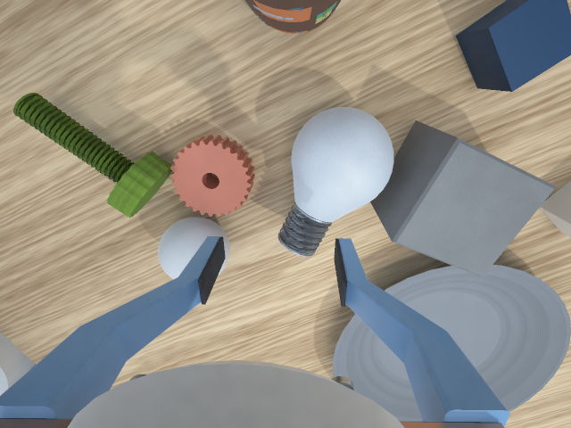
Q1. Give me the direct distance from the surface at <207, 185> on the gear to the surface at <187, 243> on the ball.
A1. approx. 4 cm

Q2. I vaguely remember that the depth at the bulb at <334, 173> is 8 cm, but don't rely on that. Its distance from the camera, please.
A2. approx. 14 cm

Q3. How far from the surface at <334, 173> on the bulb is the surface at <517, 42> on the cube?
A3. approx. 10 cm

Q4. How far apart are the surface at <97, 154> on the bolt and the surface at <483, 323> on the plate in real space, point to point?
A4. approx. 29 cm

